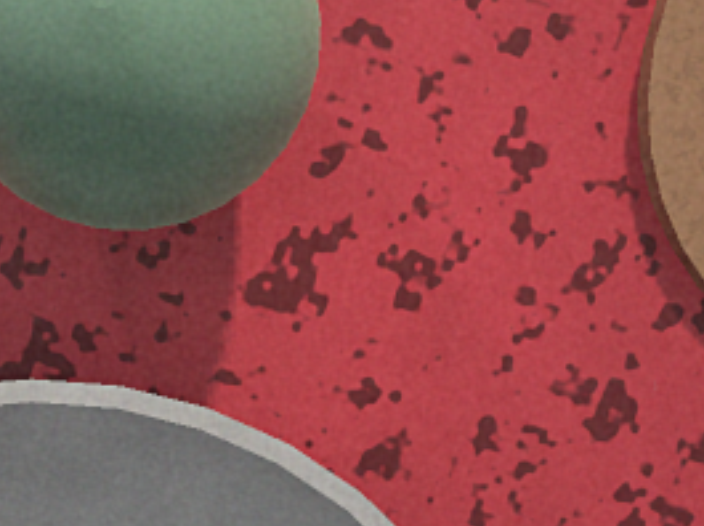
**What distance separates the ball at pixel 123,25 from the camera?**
9.4cm

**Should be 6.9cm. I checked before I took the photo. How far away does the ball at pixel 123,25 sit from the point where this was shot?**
6.9cm

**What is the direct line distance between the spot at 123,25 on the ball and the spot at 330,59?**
4.5cm

